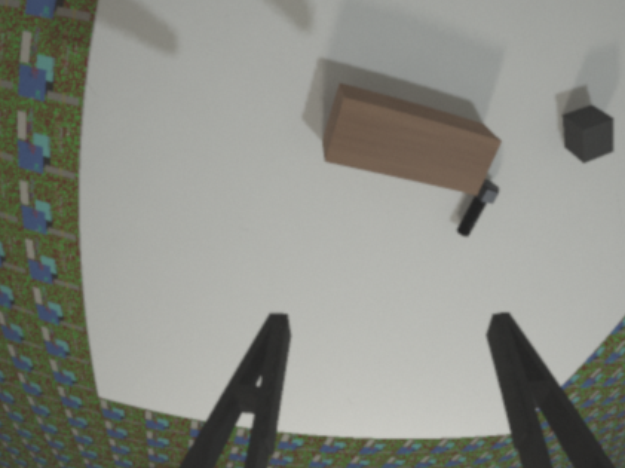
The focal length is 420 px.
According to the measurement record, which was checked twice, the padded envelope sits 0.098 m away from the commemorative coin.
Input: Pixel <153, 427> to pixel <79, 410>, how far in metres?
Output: roughly 0.359 m
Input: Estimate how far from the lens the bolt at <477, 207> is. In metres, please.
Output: roughly 0.247 m
